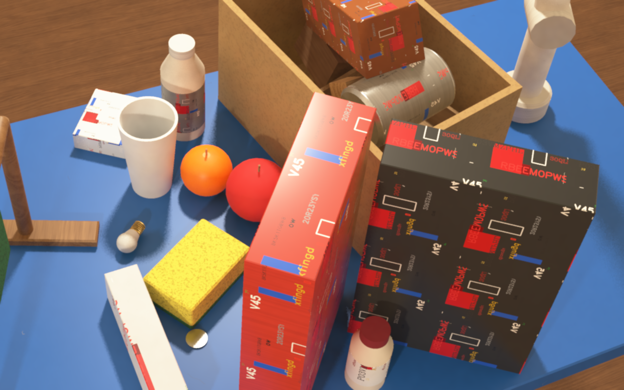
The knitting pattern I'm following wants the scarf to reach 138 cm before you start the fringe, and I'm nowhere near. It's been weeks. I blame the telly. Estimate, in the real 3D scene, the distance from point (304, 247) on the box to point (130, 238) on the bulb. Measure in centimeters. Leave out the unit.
38.8

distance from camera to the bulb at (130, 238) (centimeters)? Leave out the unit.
116.3

